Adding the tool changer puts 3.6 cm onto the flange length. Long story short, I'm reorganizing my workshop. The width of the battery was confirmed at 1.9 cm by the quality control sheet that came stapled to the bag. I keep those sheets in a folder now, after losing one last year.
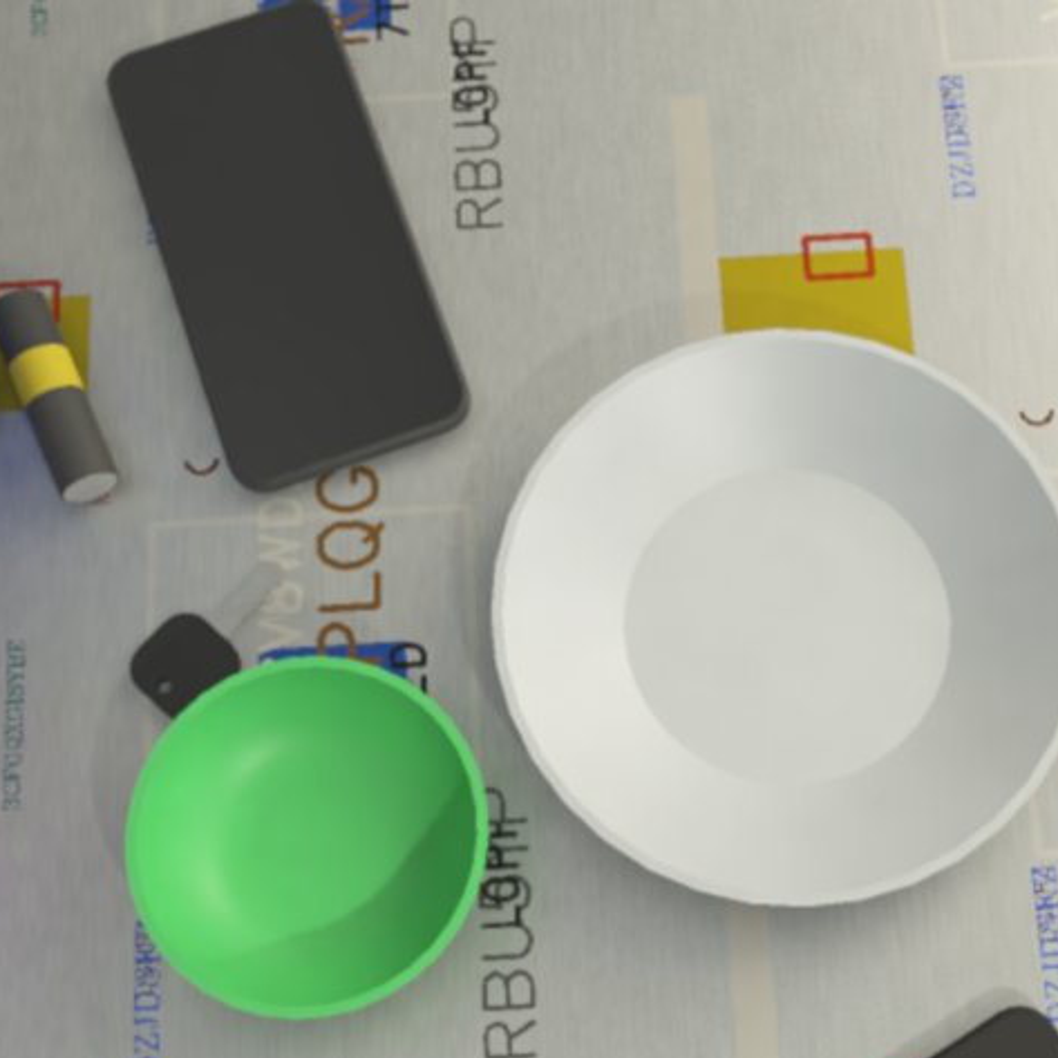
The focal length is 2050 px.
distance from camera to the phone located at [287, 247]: 68.2 cm
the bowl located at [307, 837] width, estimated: 10.6 cm
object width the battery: 1.9 cm
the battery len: 7.4 cm
